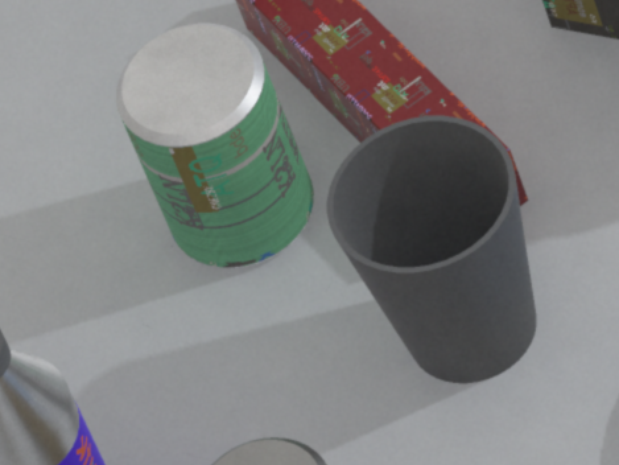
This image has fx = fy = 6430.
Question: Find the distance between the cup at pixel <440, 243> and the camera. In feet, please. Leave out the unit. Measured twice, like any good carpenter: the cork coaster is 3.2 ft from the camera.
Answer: 10.2

